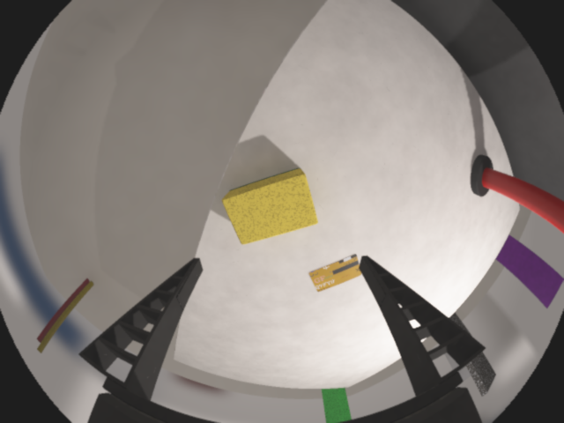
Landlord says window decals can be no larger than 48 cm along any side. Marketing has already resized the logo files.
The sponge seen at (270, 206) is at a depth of 20.8 cm.
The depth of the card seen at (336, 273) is 29.7 cm.
